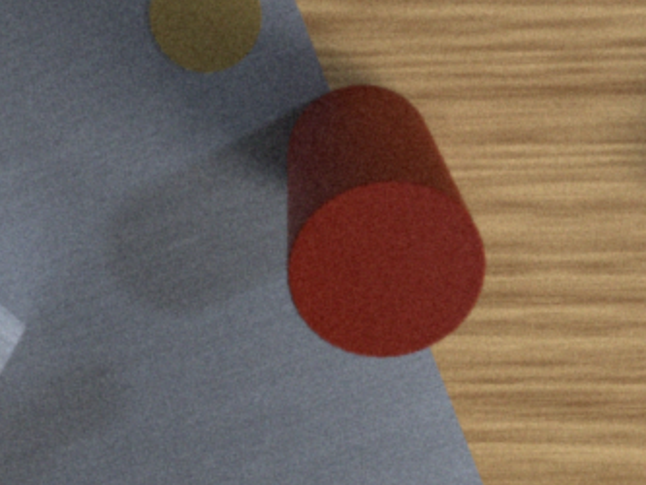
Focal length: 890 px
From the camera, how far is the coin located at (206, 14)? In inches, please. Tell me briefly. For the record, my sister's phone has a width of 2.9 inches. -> The coin located at (206, 14) has a depth from the camera of 7.3 inches.
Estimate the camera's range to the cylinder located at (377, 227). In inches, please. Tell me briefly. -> The camera sees the cylinder located at (377, 227) at a depth of 5.6 inches.
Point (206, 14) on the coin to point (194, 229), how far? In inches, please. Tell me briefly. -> Point (206, 14) on the coin and point (194, 229) are 2 inches apart.
